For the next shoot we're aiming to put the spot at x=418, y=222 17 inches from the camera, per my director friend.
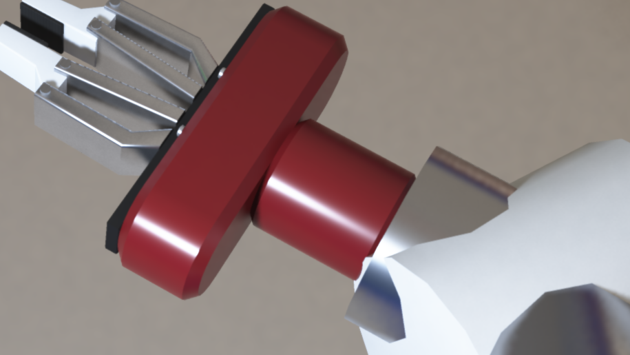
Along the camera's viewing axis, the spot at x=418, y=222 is 21.5 inches out.
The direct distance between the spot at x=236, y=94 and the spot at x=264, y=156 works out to 1.2 inches.
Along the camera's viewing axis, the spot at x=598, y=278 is 20.9 inches out.
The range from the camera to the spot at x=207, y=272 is 22 inches.
